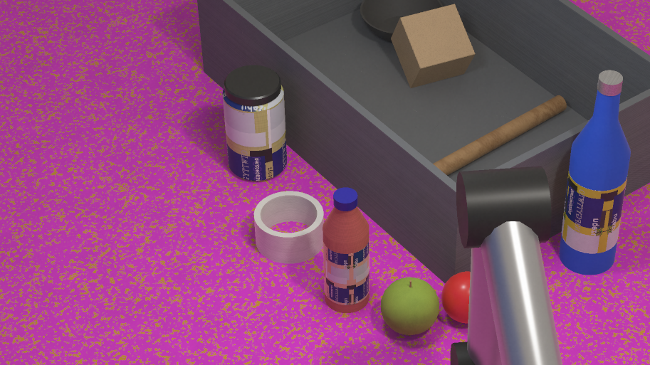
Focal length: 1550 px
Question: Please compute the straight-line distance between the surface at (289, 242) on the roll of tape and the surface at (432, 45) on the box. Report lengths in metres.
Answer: Roughly 0.44 m

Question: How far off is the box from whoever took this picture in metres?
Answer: Roughly 2.31 m

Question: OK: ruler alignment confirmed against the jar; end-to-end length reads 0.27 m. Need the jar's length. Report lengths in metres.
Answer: 0.27 m

